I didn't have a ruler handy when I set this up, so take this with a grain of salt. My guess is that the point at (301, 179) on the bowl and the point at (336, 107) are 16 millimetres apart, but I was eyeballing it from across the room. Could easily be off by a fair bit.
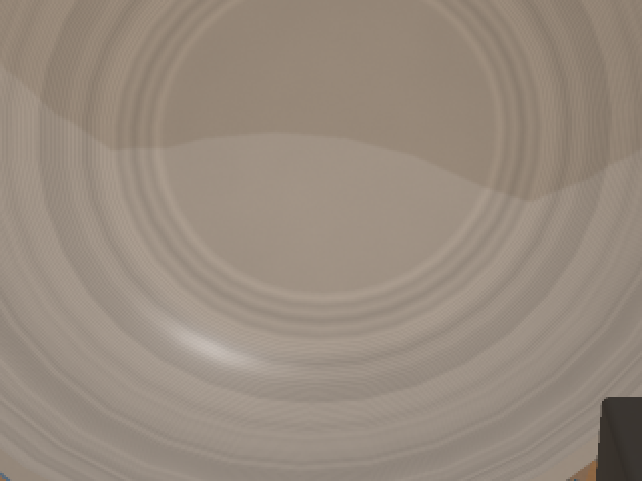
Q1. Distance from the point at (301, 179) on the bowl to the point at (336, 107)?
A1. 19 millimetres

